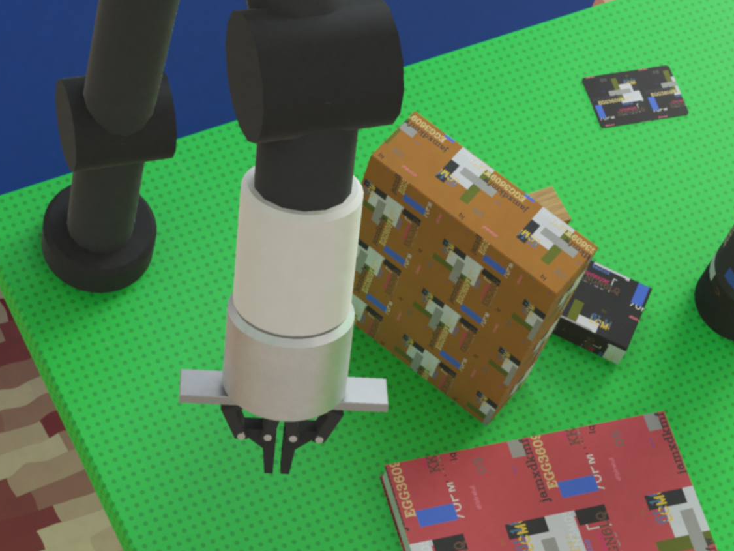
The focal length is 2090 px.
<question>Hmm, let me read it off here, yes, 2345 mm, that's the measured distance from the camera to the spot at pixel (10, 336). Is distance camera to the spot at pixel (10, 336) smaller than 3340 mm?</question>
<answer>yes</answer>
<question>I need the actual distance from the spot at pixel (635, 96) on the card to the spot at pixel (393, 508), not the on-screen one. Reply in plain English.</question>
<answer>Straight line: 468 mm.</answer>
